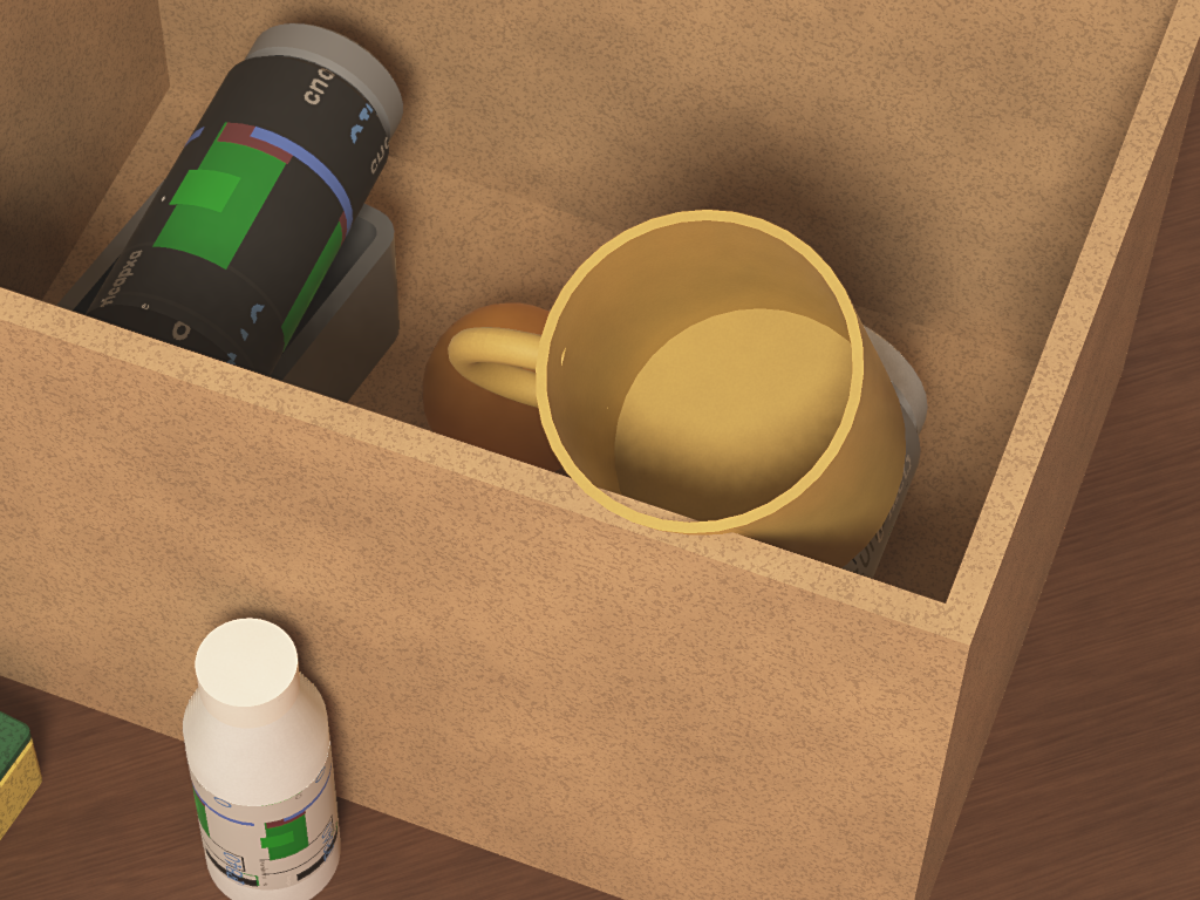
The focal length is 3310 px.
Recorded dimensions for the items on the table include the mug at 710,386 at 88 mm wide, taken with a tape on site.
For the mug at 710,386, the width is 88 mm.
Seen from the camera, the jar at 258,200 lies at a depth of 1068 mm.
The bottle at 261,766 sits 985 mm from the camera.
